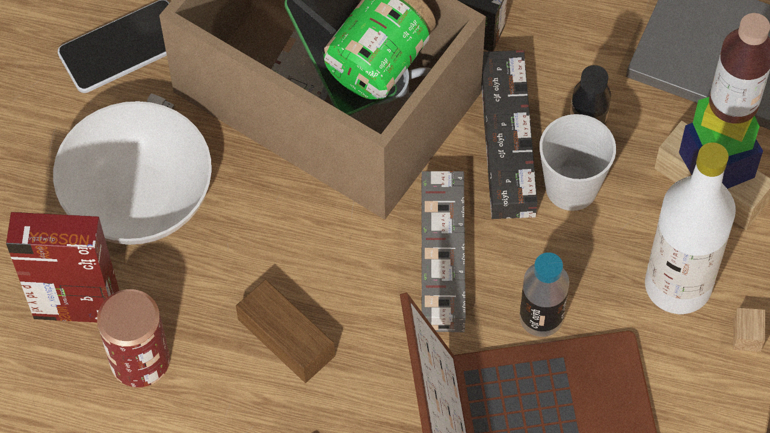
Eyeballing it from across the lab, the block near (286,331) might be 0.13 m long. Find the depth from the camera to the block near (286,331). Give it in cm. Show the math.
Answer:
True size: about 11.5 cm
Edge pixels: (247, 294), (323, 366)
Size in the image = sqrt((323 - 247)^2 + (366 - 294)^2) = 105 px
Focal length: about 2170 px
Depth = focal length * true size / size in the image = 2170 * 11.5 / 105 = 237.7 cm
